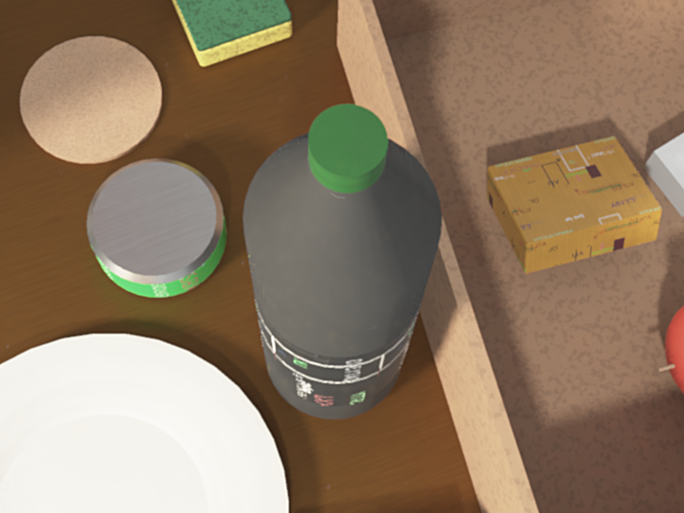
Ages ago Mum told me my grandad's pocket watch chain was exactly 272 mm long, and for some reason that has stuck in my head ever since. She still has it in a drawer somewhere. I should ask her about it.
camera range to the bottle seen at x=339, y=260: 455 mm
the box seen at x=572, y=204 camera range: 694 mm
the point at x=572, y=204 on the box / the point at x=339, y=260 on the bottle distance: 282 mm
